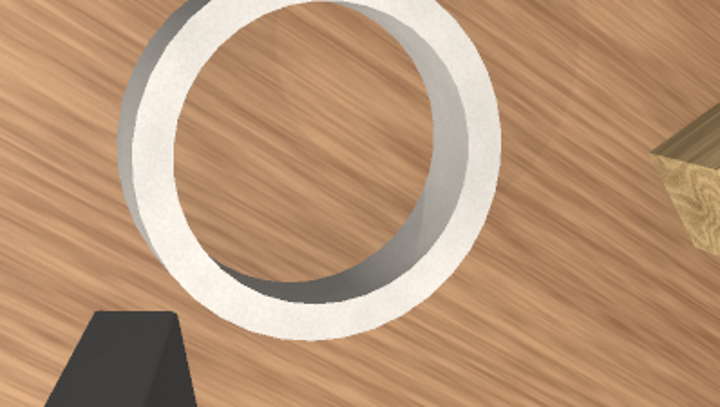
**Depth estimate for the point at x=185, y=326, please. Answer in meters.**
0.331 meters

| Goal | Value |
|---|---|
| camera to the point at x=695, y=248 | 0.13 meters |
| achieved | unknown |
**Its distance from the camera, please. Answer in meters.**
0.379 meters

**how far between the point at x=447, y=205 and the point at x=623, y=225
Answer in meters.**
0.069 meters

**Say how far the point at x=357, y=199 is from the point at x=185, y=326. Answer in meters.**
0.056 meters

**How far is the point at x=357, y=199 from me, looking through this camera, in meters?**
0.34 meters

